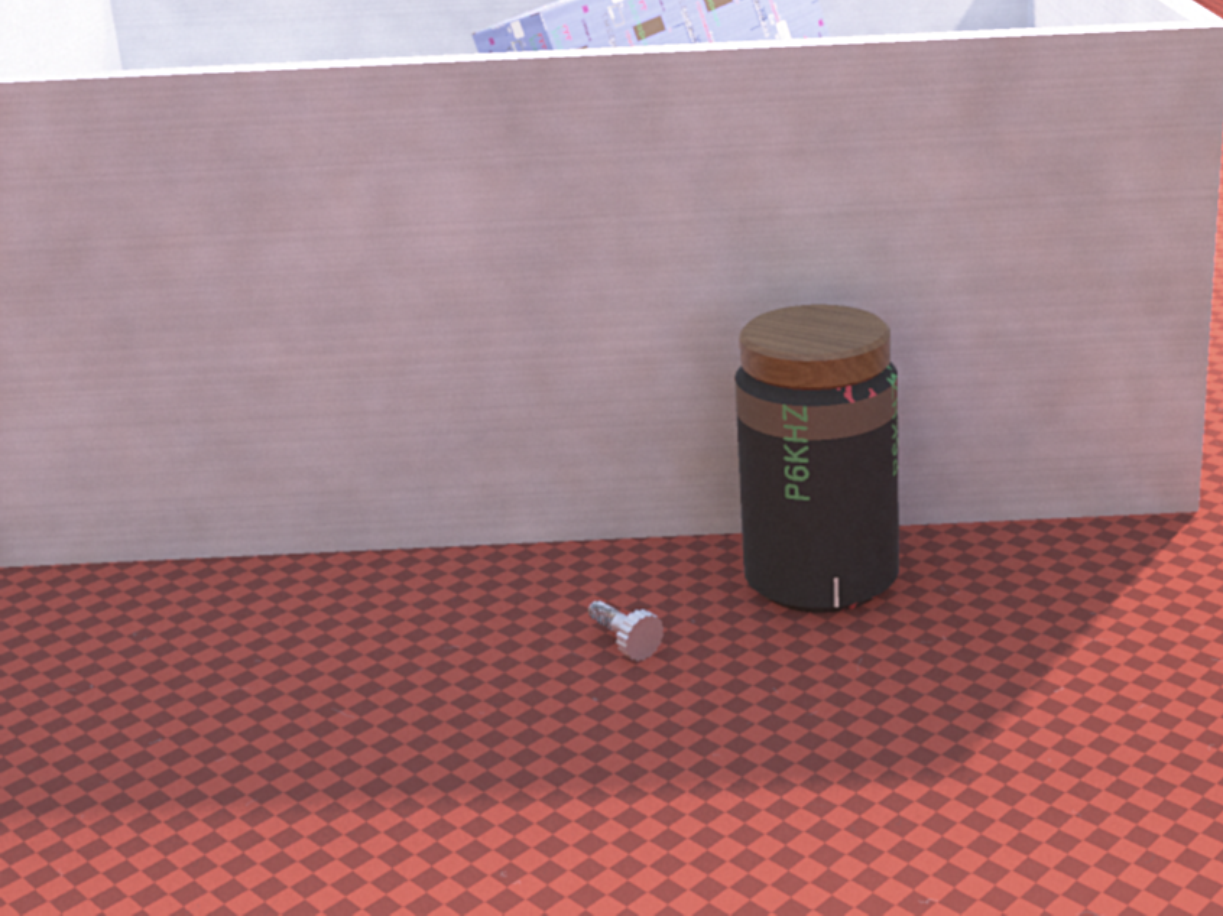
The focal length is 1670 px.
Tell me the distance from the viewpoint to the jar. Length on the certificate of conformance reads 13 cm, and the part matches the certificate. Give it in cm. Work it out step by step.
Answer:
Physical span = 13.0 cm (given)
Endpoints: (814, 305), (819, 611)
Span in pixels = sqrt((819 - 814)^2 + (611 - 305)^2) = 306 px
Distance from the camera = focal length * physical span / span in pixels = 1670 * 13.0 / 306 = 70.9 cm
